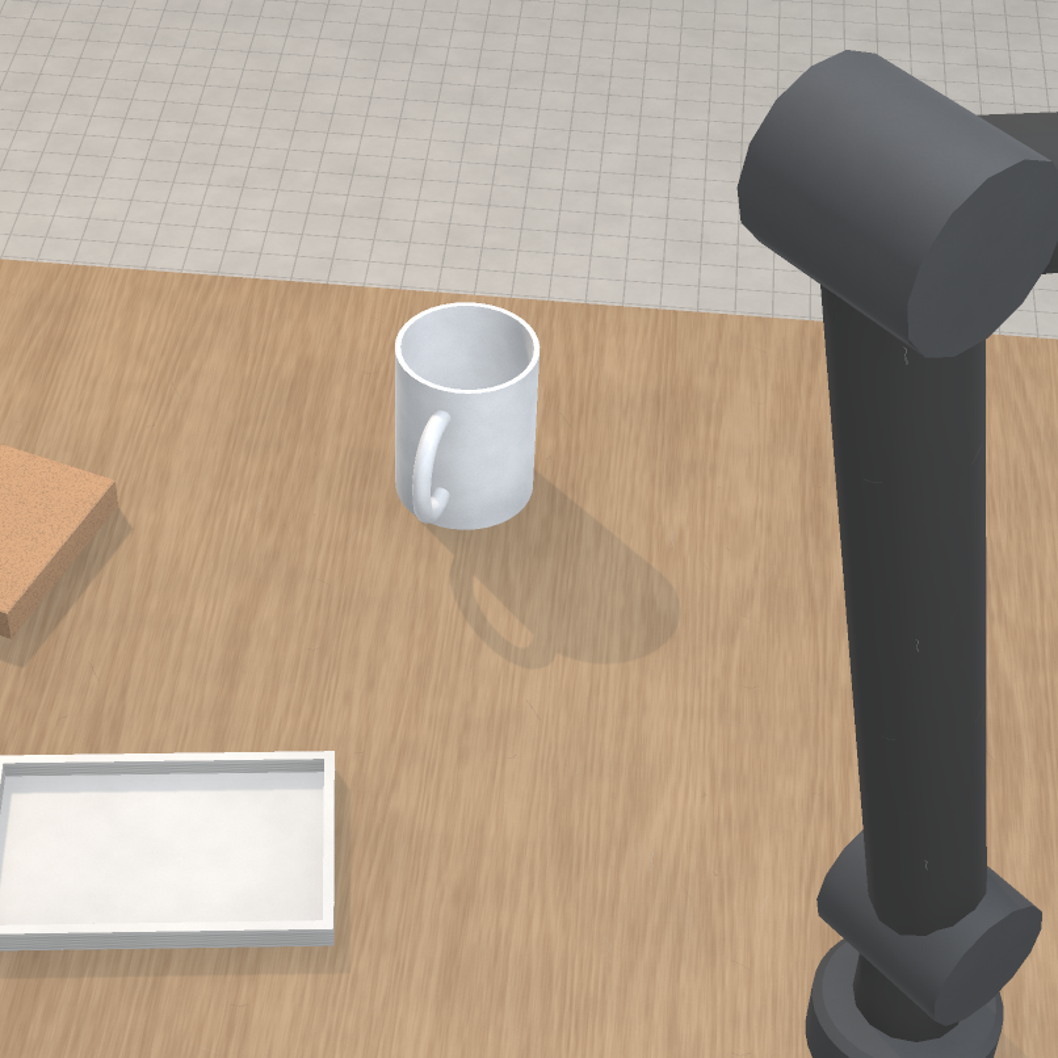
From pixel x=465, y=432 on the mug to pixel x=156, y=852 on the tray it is 28.7 centimeters.
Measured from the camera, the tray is 119.4 centimeters away.
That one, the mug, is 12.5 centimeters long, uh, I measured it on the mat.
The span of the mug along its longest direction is 12.5 centimeters.
